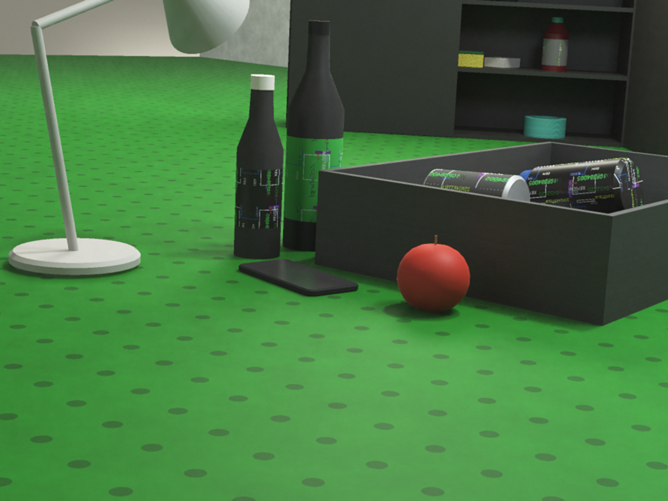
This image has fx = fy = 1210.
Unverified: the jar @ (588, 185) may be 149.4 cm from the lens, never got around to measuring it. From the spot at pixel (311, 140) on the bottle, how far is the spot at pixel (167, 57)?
Around 486.4 cm
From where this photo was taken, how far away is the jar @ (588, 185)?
Around 147.4 cm
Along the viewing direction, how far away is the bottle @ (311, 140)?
Around 158.5 cm
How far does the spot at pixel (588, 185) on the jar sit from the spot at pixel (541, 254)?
Around 18.3 cm
